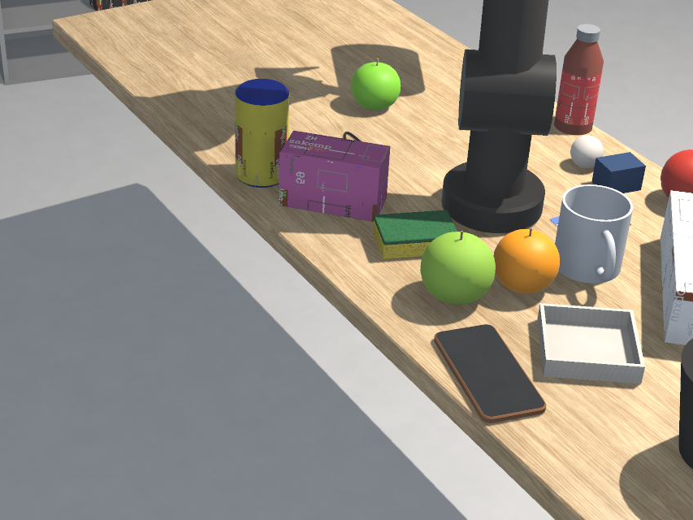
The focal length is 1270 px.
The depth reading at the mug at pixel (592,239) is 1.42 m.
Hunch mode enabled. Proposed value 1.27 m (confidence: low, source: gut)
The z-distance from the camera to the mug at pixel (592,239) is 1.42 m.
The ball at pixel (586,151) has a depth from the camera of 1.64 m.
